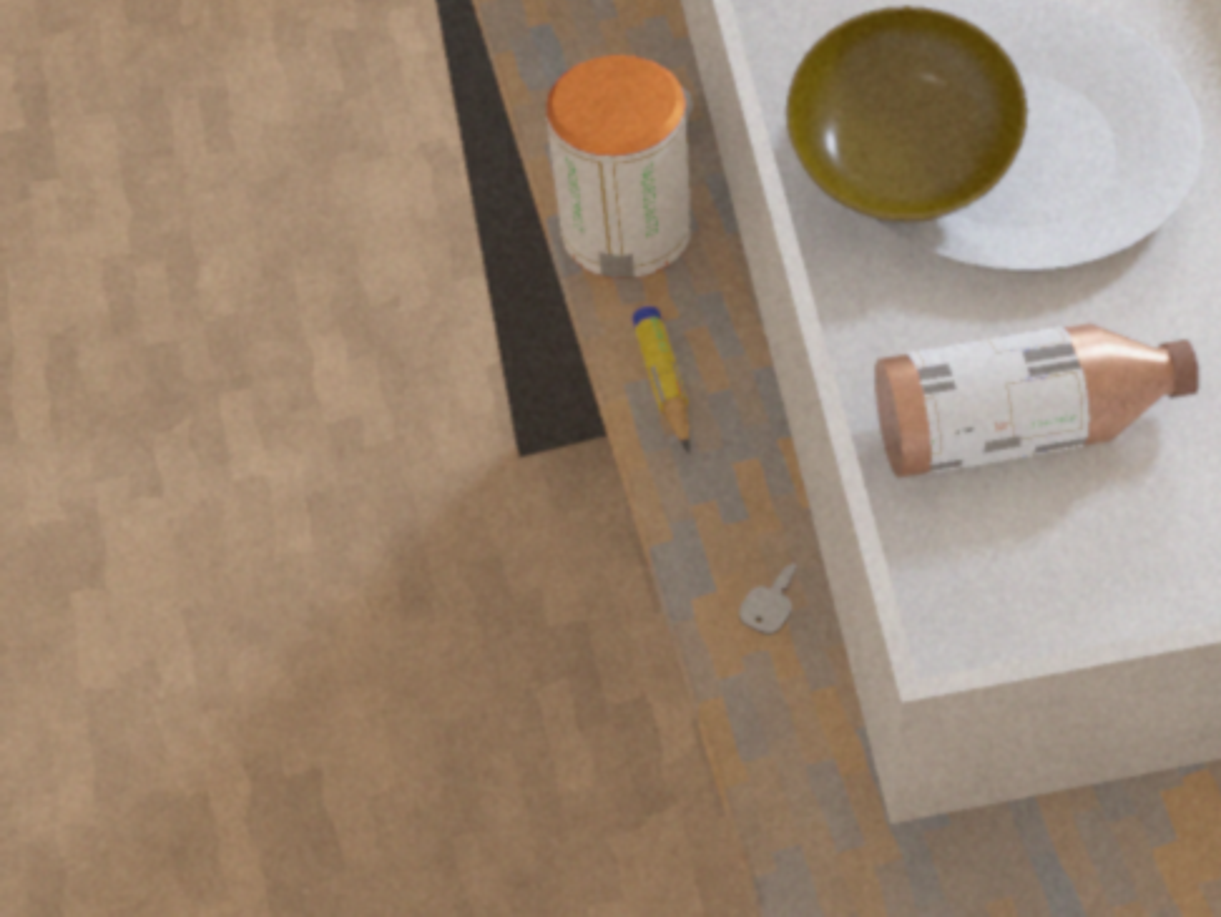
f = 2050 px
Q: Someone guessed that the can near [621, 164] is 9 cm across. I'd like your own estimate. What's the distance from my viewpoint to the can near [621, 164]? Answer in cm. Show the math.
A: Real span ≈ 7.1 cm
Edge pixels: (554, 170), (687, 163)
Span in pixels = sqrt((687 - 554)^2 + (170 - 163)^2) = 133 px
Depth = focal length * real span / span in pixels = 2050 * 7.1 / 133 = 109.4 cm
